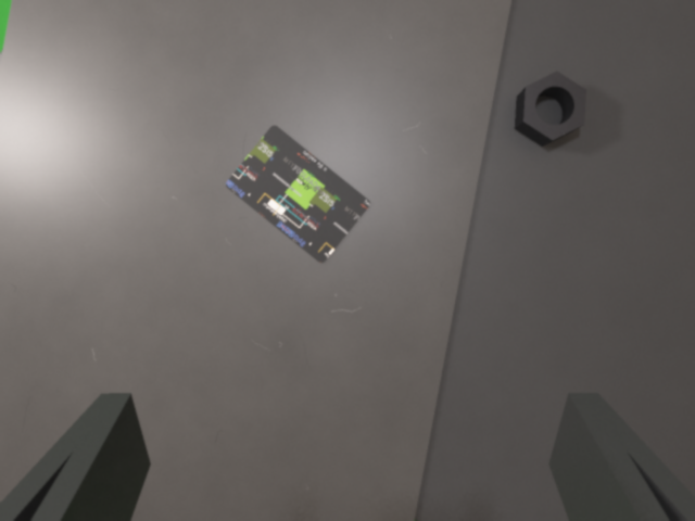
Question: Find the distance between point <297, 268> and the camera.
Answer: 358 mm.

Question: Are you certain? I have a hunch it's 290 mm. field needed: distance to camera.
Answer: 358 mm.

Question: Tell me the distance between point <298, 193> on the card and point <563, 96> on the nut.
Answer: 186 mm.

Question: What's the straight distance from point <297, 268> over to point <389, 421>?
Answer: 121 mm.

